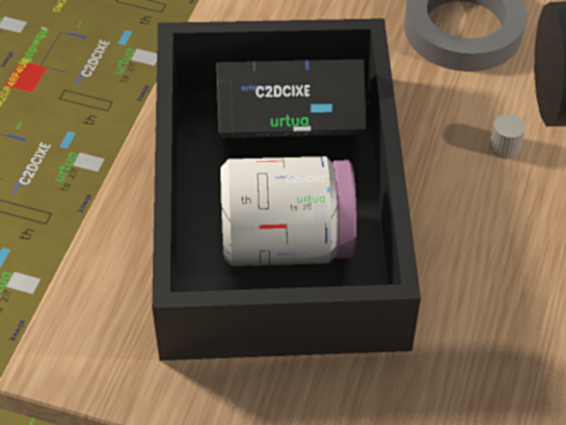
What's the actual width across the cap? 1in
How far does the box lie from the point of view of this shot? 41.6in
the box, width 2.4in
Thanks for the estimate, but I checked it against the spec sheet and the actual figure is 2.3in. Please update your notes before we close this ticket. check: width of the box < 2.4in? yep
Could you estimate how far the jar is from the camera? 37.1in
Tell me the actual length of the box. 4.6in
